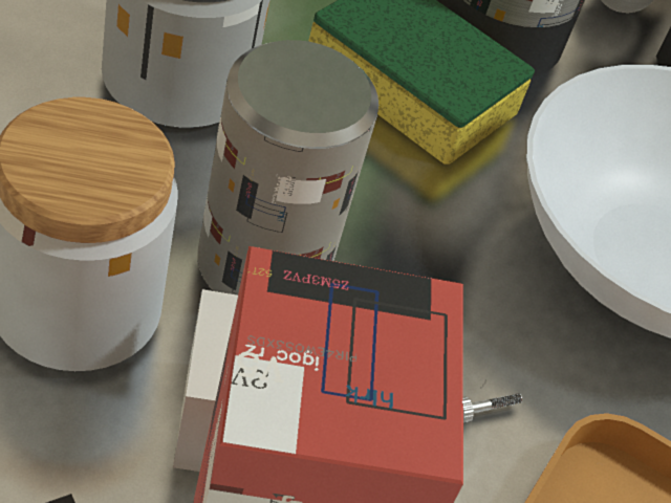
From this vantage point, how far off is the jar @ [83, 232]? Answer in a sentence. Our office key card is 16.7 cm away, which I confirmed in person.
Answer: The jar @ [83, 232] has a depth from the camera of 49.9 cm.
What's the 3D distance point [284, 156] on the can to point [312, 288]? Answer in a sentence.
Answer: The segment joining point [284, 156] on the can and point [312, 288] has a length of 14.9 cm.
